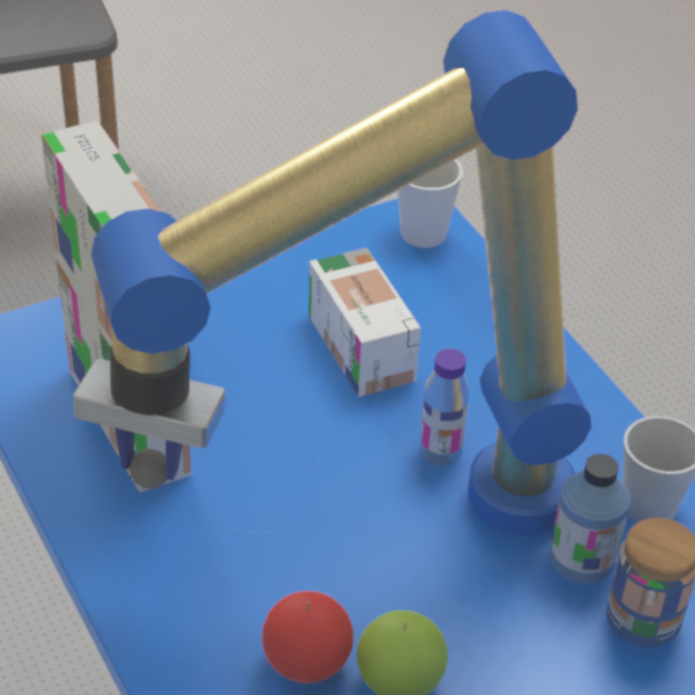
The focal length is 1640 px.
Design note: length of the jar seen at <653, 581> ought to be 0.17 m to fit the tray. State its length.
Approximately 0.12 m.
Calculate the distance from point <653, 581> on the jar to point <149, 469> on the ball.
Approximately 0.45 m.
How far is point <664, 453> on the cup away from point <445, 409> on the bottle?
Approximately 0.22 m.
